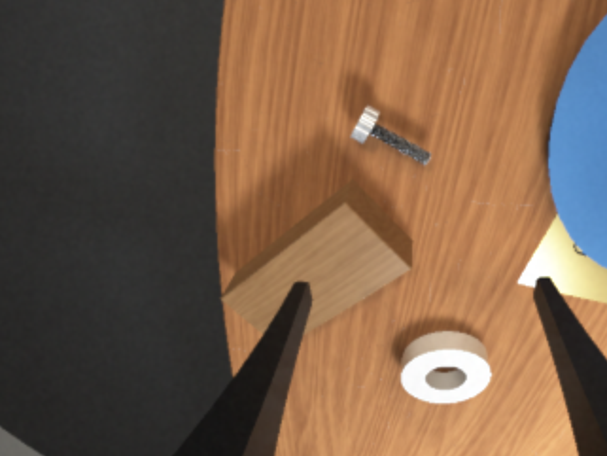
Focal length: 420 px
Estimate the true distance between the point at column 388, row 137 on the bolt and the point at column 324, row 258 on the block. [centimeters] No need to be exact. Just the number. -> 8
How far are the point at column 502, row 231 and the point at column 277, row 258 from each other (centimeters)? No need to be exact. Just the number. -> 14
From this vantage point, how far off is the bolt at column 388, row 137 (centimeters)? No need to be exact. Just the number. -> 21
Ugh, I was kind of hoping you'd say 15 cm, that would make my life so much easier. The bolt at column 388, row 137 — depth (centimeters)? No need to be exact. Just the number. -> 21
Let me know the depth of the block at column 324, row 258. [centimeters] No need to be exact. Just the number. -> 24
